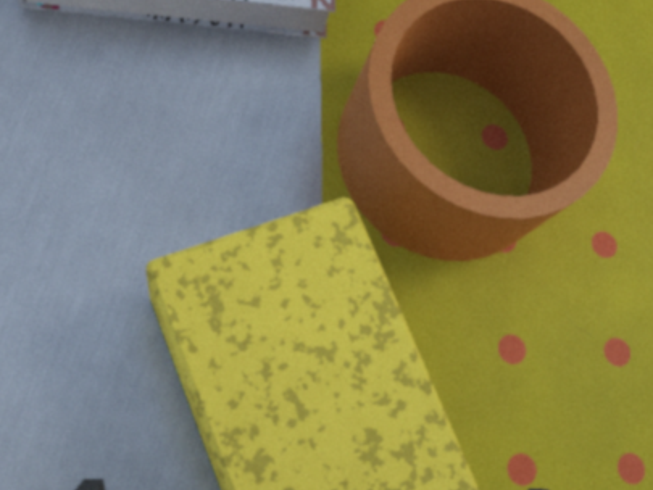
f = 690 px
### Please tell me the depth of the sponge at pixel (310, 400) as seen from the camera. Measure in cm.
20.3 centimetres.

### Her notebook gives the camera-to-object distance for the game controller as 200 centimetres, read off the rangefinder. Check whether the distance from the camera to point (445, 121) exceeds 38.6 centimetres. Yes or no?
No.

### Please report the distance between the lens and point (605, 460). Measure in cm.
26 centimetres.

